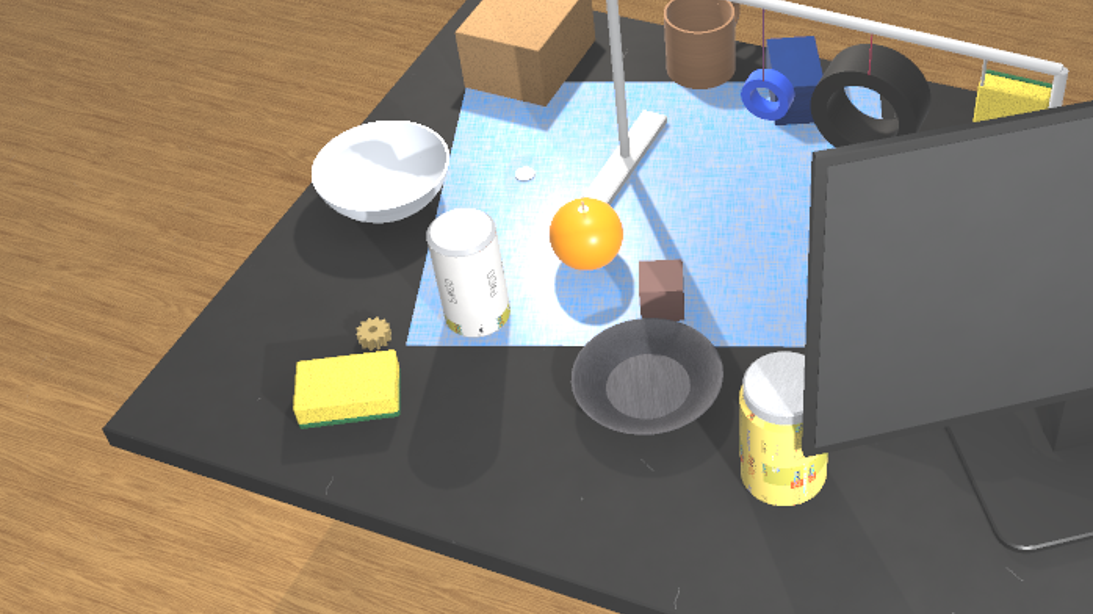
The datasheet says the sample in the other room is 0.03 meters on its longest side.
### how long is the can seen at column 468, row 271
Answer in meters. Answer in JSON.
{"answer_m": 0.13}

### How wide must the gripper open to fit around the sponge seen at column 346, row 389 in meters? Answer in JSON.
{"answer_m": 0.06}

